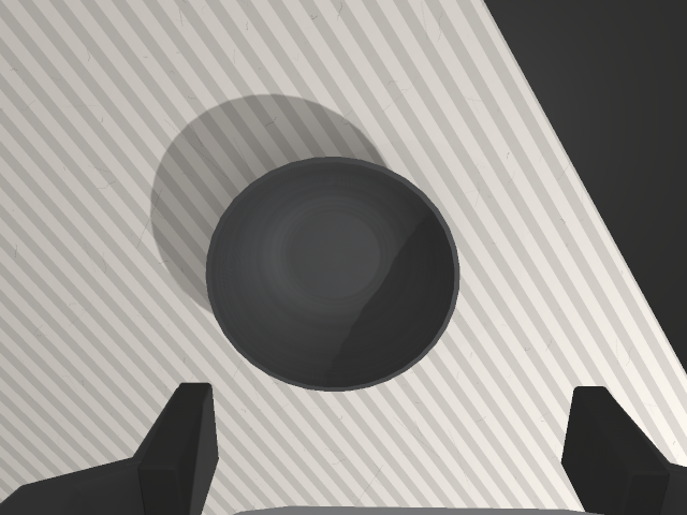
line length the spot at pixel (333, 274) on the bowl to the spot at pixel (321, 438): 13.2 centimeters
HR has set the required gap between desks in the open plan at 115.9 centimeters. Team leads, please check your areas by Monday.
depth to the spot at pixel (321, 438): 41.5 centimeters
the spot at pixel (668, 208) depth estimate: 111.6 centimeters
